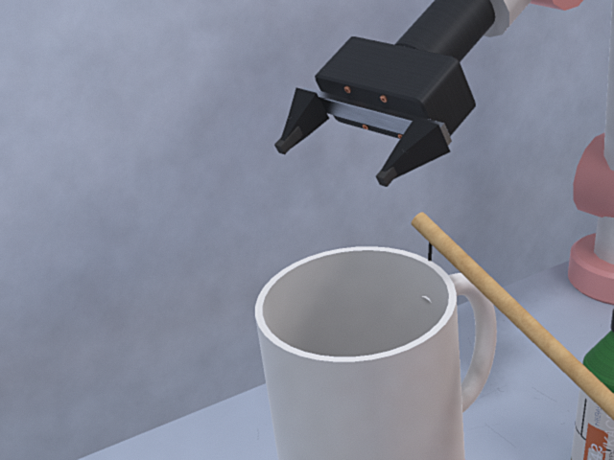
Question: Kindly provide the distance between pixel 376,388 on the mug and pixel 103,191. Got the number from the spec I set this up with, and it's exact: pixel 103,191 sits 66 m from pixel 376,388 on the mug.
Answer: 66 m can't be right. It looks like about 66.4 cm.

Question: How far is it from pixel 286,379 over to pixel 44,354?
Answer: About 67.6 cm apart.

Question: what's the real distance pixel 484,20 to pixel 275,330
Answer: I'd say 40.6 cm.

